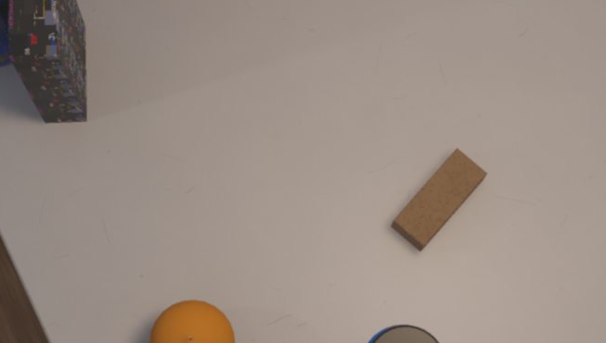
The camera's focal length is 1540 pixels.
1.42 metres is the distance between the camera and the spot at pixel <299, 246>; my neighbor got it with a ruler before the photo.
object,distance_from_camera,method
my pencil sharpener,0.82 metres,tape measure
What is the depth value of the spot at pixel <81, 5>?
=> It's 1.47 metres away.
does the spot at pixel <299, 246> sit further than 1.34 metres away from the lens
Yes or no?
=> yes
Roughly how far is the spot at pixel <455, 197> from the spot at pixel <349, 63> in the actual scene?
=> It comes to 0.17 metres.
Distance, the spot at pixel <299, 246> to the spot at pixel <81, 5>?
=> 0.31 metres
